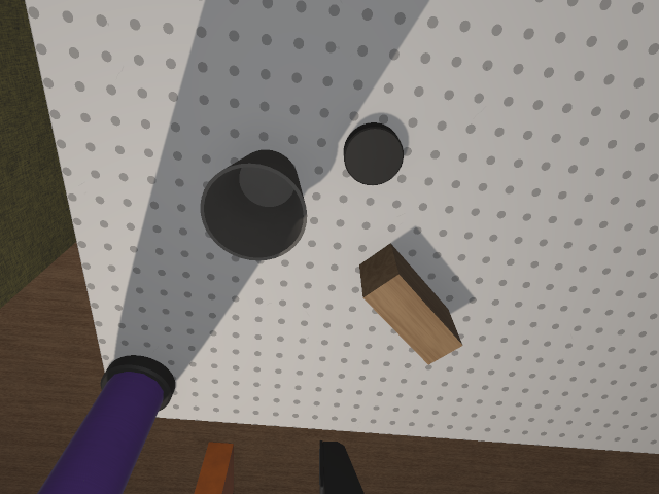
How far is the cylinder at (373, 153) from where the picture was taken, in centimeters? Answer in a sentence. The cylinder at (373, 153) is at a depth of 38.4 cm.
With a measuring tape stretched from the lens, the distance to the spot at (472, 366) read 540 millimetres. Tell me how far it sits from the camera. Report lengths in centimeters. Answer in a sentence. The spot at (472, 366) has a depth from the camera of 54 cm.
